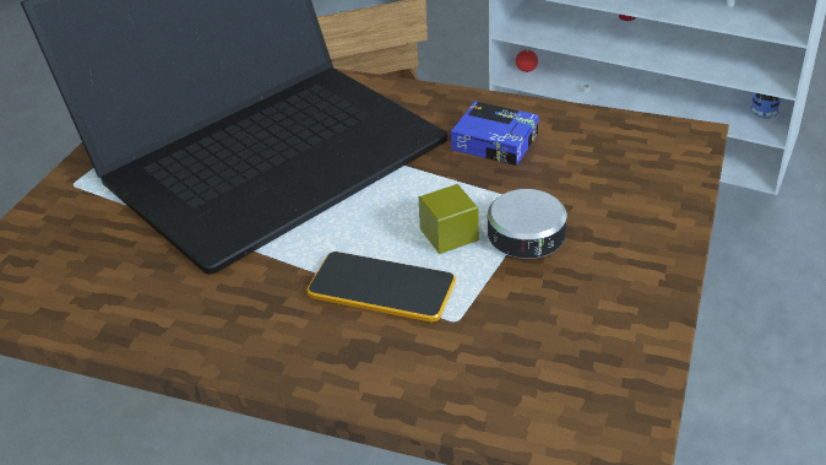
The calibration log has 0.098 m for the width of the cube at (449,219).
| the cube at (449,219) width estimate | 0.098 m |
